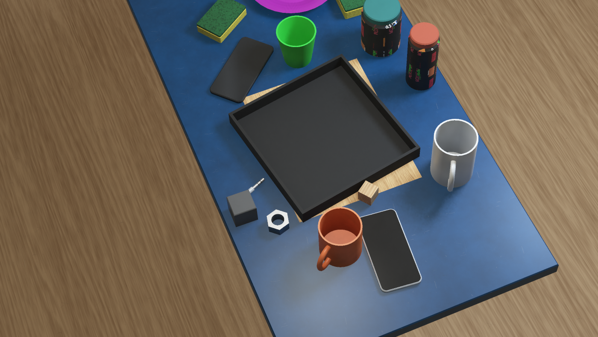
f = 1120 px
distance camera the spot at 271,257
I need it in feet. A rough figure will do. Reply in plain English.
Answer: 7 feet, roughly.
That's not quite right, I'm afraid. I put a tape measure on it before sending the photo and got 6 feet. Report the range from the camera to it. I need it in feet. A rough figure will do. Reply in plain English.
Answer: 6 feet.
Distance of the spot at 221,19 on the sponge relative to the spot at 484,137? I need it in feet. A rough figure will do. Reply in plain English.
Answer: I get 3 feet.
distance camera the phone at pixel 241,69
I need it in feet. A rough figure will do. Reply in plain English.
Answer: That's 7 feet.
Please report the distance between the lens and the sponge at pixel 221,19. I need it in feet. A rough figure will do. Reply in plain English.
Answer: It's 7 feet away.
